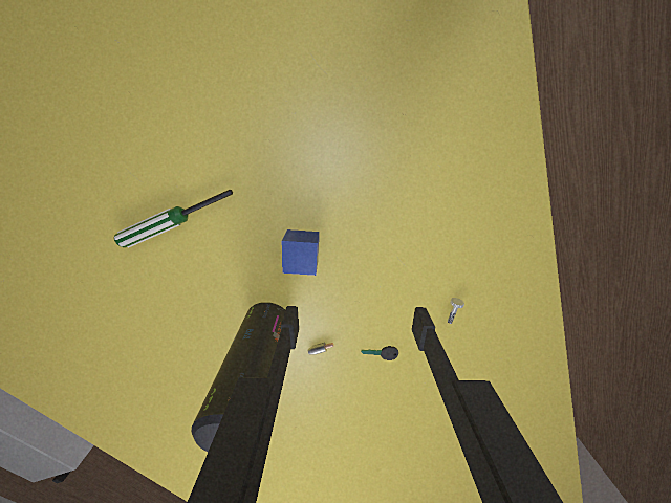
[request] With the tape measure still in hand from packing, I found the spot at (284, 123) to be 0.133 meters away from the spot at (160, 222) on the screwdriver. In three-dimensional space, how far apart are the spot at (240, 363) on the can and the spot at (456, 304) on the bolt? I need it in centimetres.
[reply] 20.6cm.
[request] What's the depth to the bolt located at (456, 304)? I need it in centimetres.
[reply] 25.3cm.
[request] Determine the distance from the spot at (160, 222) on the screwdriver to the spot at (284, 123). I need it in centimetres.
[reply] 13.3cm.
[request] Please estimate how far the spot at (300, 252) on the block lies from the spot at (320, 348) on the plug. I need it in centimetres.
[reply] 13.2cm.
